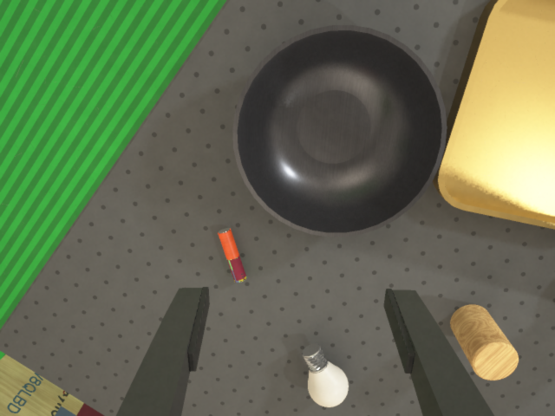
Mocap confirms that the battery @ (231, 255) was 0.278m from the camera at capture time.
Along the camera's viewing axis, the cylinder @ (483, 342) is 0.255m out.
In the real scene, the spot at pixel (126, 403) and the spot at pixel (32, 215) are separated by 0.952m, point to point.
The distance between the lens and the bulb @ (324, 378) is 0.287m.
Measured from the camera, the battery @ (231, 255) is 0.278m away.
